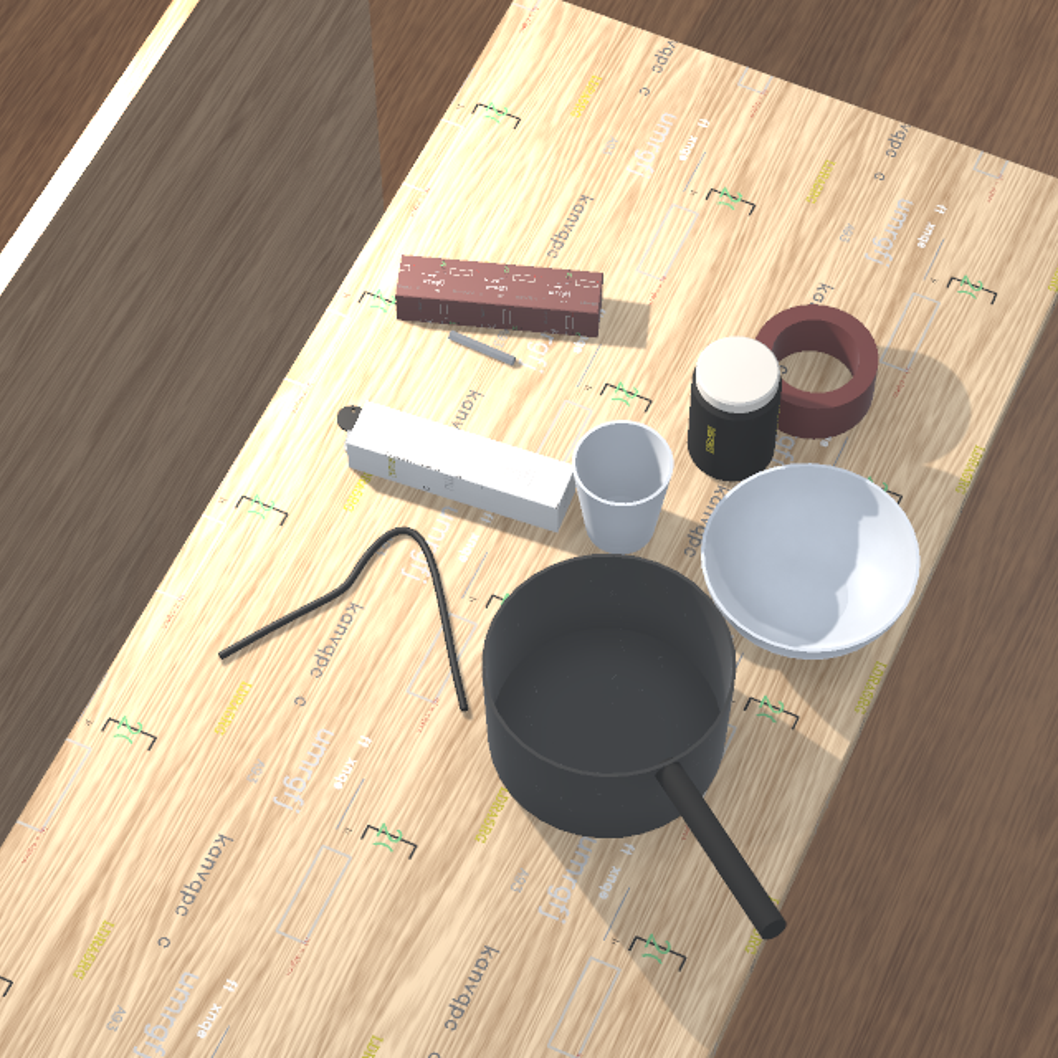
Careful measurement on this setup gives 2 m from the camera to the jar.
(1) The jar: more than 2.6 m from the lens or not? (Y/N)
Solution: N.
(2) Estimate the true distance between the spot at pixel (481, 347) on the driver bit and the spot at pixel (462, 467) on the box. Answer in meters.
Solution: About 0.1 m.
